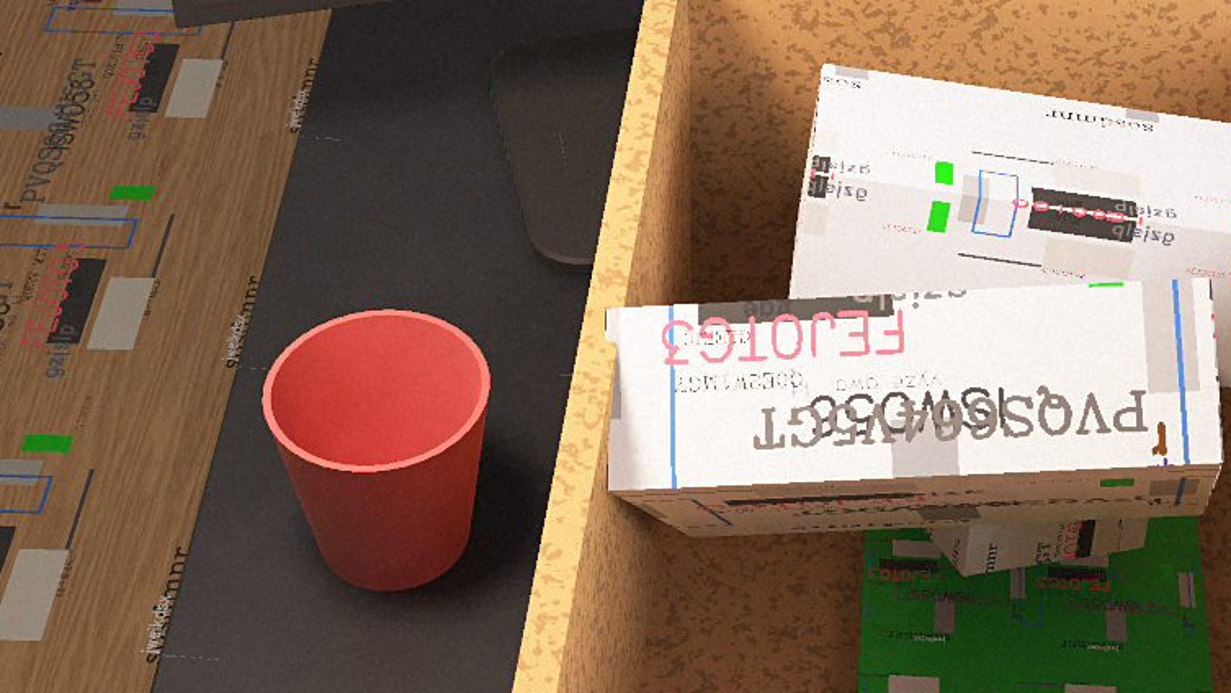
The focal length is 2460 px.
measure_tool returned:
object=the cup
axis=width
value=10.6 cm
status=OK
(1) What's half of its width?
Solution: 5.3 cm.
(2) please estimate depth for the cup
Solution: 129.8 cm.
